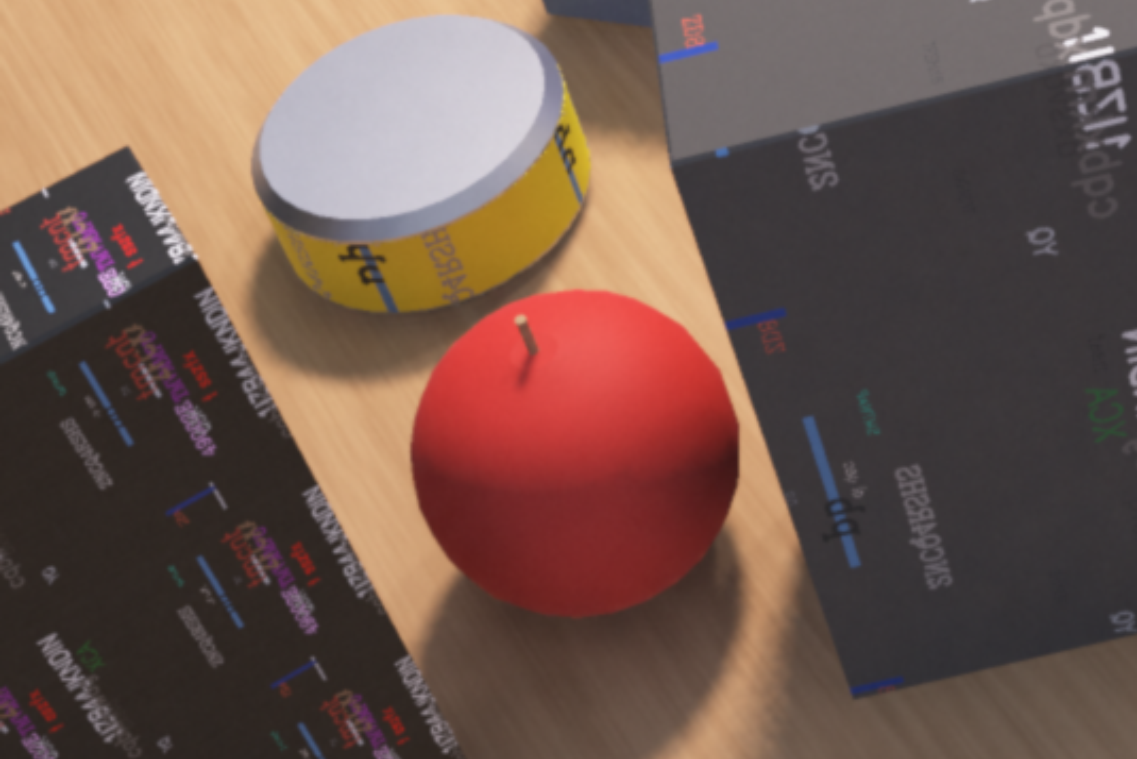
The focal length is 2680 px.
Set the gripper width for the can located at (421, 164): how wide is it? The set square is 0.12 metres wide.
I'd say 0.082 metres.
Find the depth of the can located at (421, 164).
Estimated at 0.68 metres.
